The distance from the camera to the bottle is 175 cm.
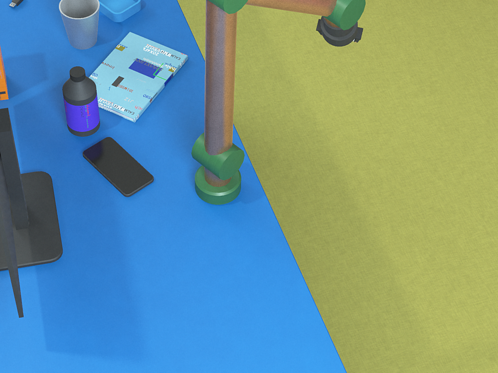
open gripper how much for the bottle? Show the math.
Distance ≈ 175.0 cm (as stated)
Edge pixels: (64, 103), (97, 99)
Span in the image = √((97 - 64)² + (103 - 99)²) = 33 px
Focal length ≈ 1250 px
Real span = distance × span in the image / focal length = 175.0 × 33 / 1250 = 4.6 cm
